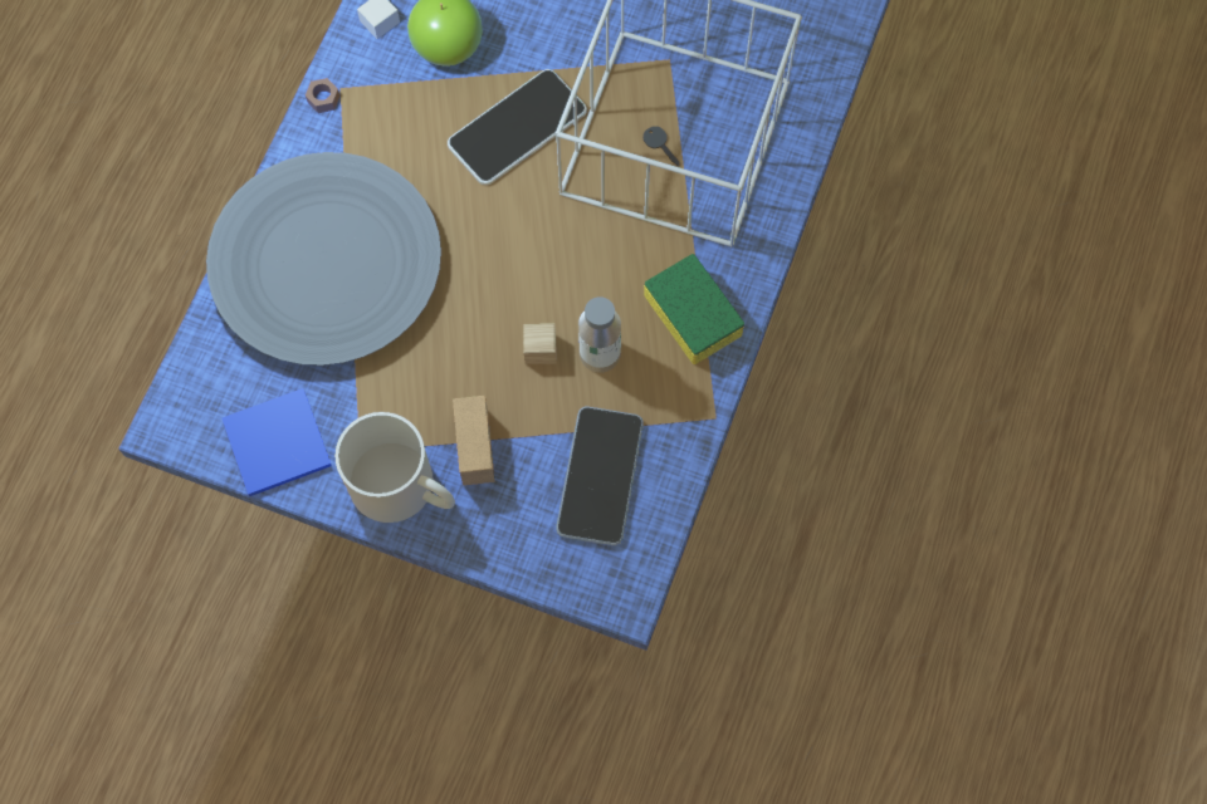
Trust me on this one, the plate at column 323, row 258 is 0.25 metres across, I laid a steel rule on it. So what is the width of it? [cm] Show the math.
Real size ≈ 25.0 cm (from the question)
Answer: 25.0 cm
